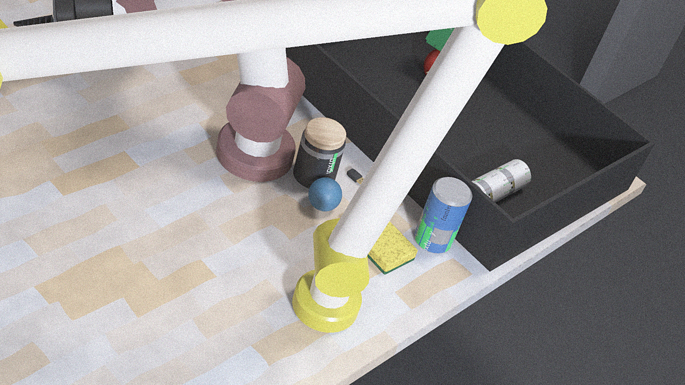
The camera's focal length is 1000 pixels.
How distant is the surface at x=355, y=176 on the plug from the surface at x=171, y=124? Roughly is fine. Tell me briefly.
Straight line: 33 cm.
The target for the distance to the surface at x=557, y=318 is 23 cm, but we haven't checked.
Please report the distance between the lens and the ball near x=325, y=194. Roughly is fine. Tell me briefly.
Roughly 164 cm from the viewpoint.
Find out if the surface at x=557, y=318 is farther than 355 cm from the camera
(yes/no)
No
